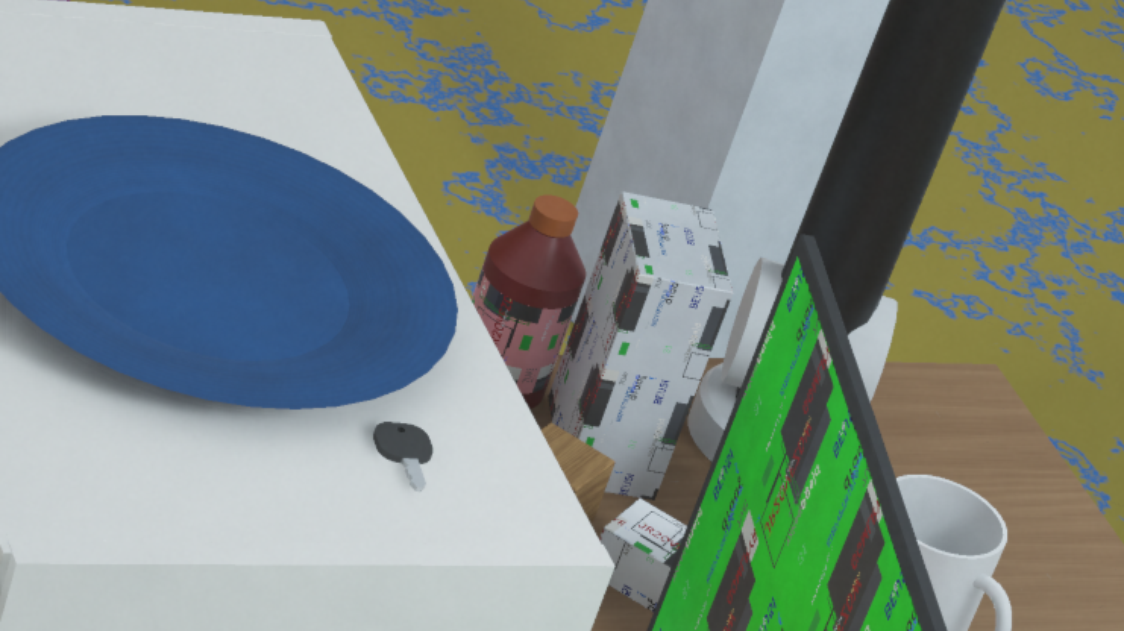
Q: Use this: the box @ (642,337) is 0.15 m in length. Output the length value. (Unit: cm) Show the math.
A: True size ≈ 15.0 cm (from the question)
There's nothing to calculate: the length is 15.0 cm.
